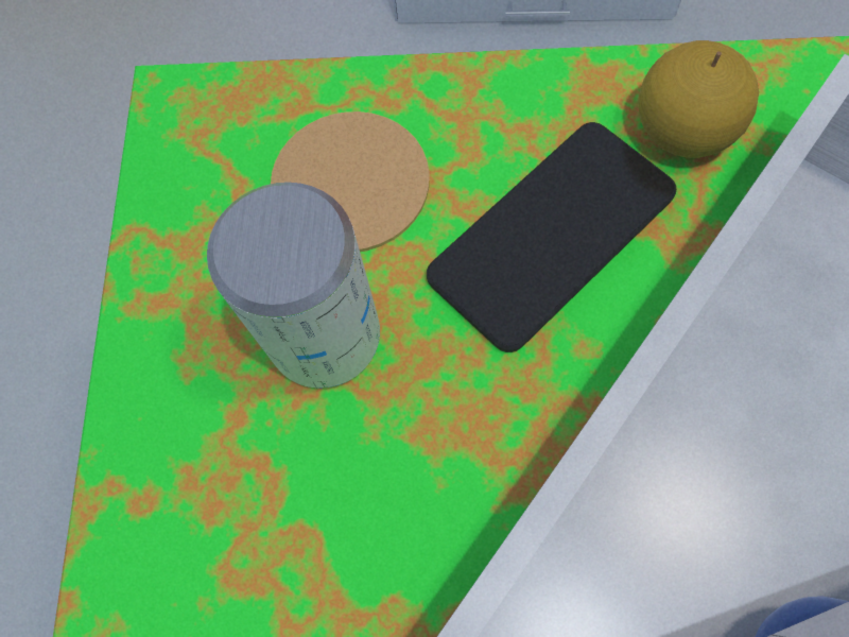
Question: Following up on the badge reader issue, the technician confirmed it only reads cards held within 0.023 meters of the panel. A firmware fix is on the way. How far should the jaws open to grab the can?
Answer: about 0.064 meters

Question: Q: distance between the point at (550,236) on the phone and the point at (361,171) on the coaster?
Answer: about 0.126 meters

